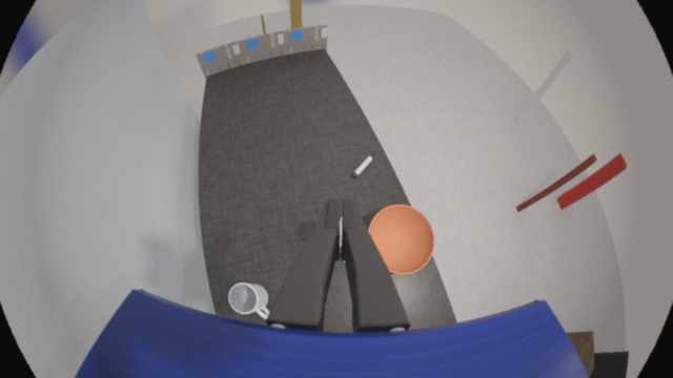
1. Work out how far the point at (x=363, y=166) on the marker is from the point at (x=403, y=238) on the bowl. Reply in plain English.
Taking depth into account, the point at (x=363, y=166) on the marker and the point at (x=403, y=238) on the bowl are 236 mm apart.
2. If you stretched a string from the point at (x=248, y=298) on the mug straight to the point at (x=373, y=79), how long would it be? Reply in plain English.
A straight line from the point at (x=248, y=298) on the mug to the point at (x=373, y=79) would be 2399 mm long.
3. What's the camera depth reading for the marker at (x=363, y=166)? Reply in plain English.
In camera coordinates, the marker at (x=363, y=166) has a depth of 639 mm.
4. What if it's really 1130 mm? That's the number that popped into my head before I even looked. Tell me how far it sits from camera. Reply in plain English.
The marker at (x=363, y=166) sits 639 mm from the camera.
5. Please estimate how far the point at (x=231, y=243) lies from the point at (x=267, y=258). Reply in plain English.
The Euclidean distance from the point at (x=231, y=243) to the point at (x=267, y=258) measures 110 mm.
